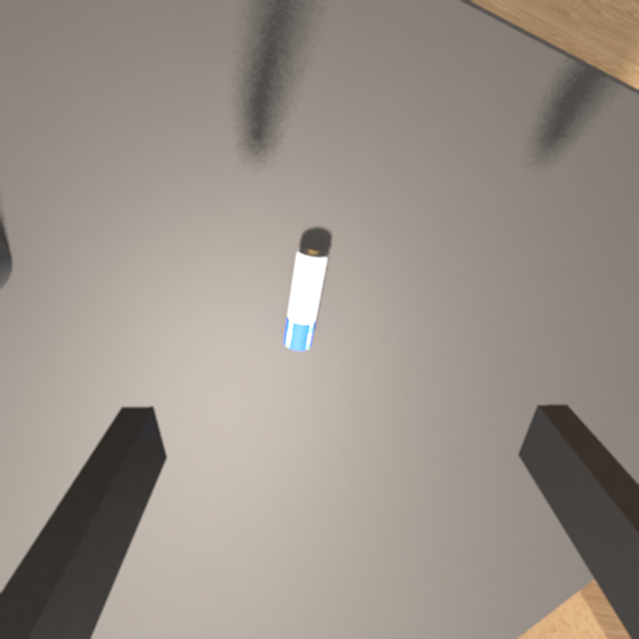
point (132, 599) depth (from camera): 32.3 cm
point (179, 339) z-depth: 19.7 cm
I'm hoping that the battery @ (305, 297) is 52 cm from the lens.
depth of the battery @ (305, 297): 17.2 cm
